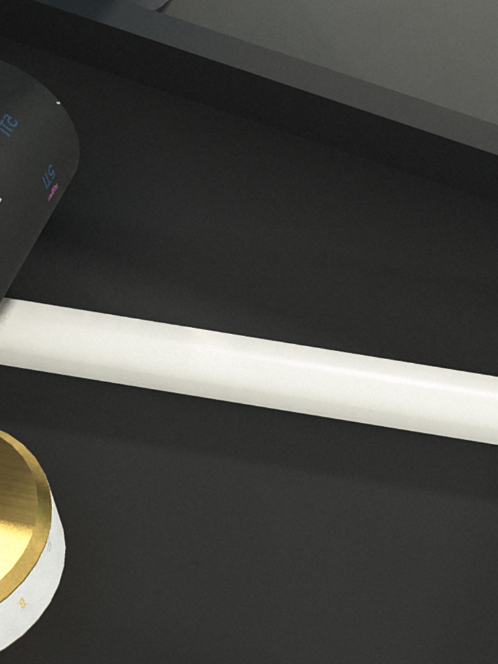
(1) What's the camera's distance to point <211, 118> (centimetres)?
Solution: 67.3
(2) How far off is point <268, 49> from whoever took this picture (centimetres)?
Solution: 60.2
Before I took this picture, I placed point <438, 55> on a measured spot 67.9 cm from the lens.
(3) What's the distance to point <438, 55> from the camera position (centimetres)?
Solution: 67.9
